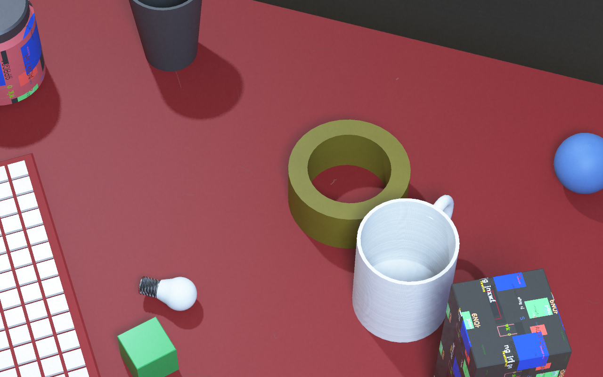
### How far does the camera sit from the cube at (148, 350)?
4 feet

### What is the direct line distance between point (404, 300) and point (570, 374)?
0.5 feet

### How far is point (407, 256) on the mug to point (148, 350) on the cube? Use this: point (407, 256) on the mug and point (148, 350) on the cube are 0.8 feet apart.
0.8 feet

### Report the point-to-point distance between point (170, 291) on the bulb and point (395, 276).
0.6 feet

